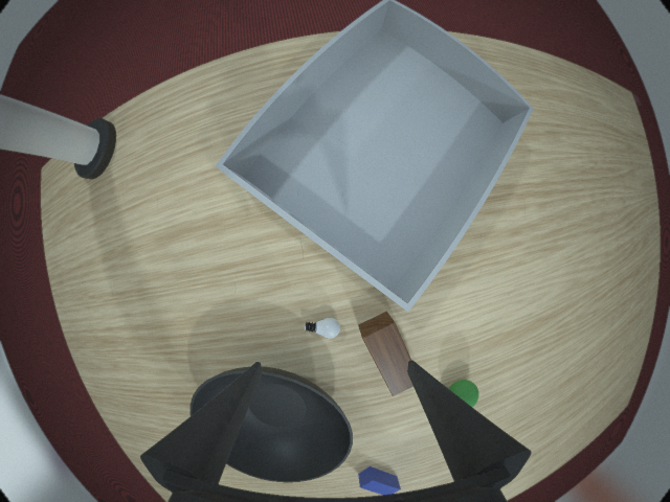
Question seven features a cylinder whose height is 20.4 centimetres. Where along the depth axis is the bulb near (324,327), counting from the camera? ~24.6 centimetres
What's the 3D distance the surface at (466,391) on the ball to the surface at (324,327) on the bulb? ~18.9 centimetres
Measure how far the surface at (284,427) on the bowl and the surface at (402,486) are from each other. ~25.6 centimetres
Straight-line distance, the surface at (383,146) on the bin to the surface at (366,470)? ~44.1 centimetres
